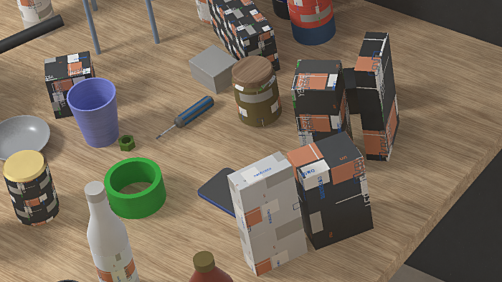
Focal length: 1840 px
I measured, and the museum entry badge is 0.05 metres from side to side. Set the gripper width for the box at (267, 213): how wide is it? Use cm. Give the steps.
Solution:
Depth: about 276.9 cm
Endpoints: (237, 220), (299, 206)
Apparent size = sqrt((299 - 237)^2 + (220 - 206)^2) = 64 px
Real size = depth * apparent size / focal length = 276.9 * 64 / 1840 = 9.6 cm
